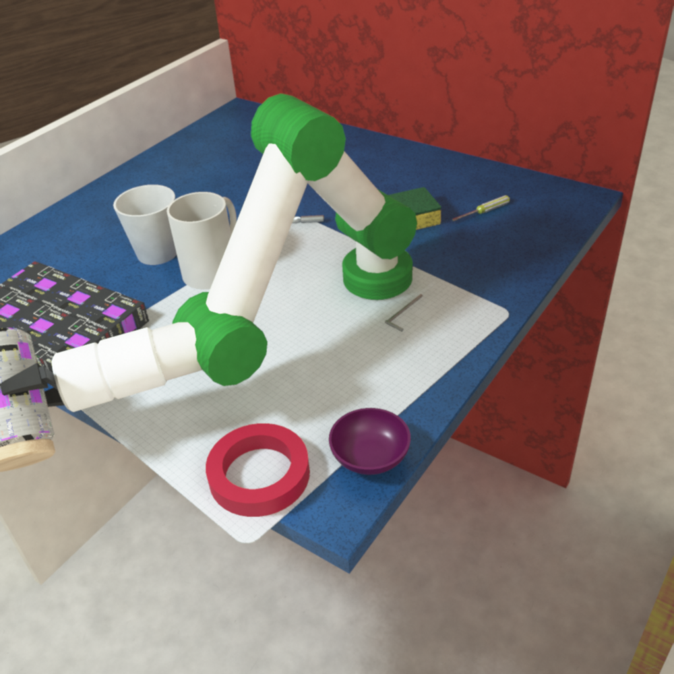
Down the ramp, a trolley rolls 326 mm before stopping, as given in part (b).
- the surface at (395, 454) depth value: 856 mm
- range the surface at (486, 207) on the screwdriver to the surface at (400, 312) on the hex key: 295 mm
